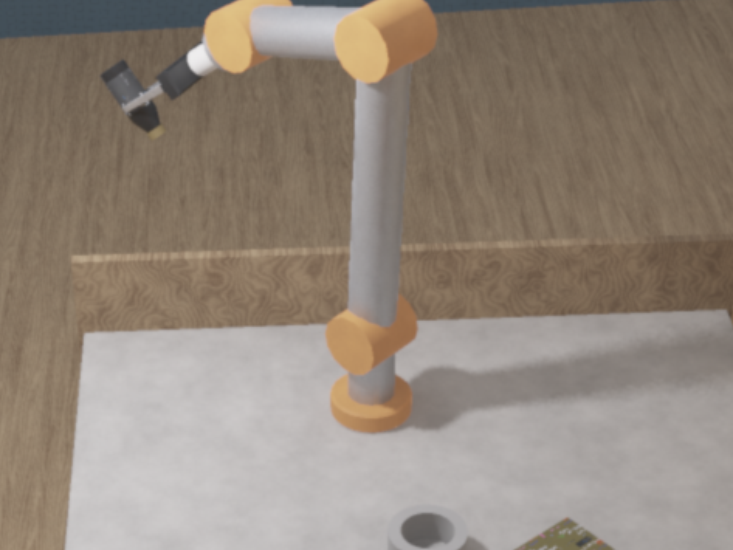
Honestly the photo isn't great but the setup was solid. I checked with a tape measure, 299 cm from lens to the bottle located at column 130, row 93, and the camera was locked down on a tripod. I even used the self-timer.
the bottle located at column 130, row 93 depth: 299 cm
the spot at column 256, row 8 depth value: 280 cm
